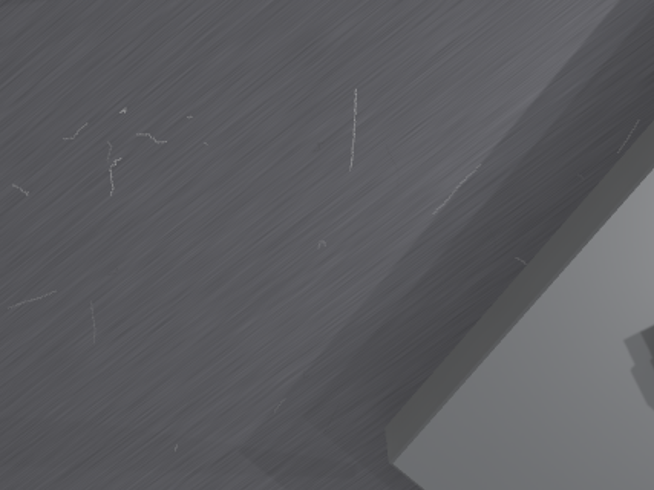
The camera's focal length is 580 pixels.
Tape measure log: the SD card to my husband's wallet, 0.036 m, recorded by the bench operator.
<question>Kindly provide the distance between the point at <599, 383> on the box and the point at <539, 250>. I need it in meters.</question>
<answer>0.049</answer>
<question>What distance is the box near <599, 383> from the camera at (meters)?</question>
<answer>0.163</answer>
